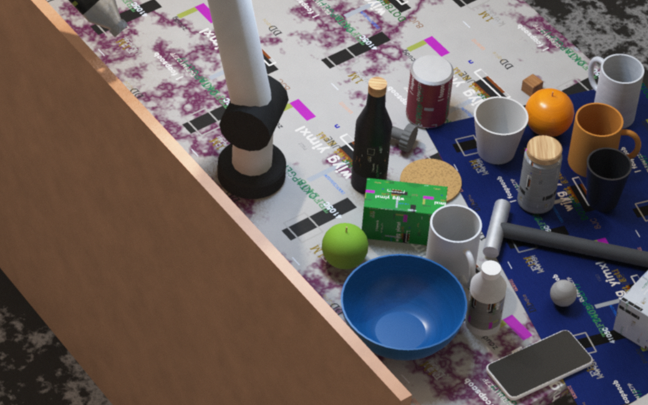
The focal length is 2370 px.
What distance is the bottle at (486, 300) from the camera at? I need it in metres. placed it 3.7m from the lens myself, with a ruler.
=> 3.7 metres
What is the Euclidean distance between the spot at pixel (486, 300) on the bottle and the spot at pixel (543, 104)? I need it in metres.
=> roughly 0.47 metres
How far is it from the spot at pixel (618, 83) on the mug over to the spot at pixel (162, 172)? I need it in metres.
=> roughly 0.81 metres
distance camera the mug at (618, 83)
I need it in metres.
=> roughly 4.02 metres
